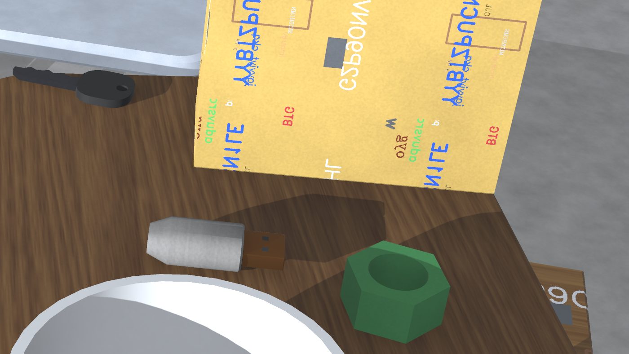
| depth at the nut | 0.399 meters |
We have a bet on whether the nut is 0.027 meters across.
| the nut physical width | 0.029 meters |
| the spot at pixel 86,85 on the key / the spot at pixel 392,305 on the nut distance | 0.148 meters |
